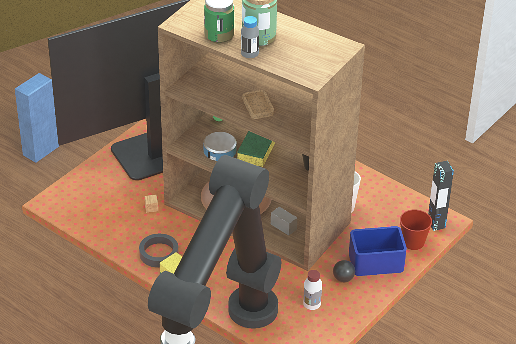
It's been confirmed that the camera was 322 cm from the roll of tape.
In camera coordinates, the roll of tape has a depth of 322 cm.
